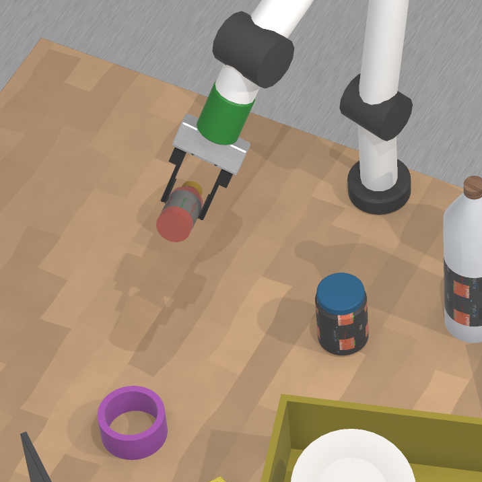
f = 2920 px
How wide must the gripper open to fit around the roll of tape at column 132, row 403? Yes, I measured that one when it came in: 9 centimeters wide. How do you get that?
True size = 9.0 cm, as given
So the width is 9.0 cm.
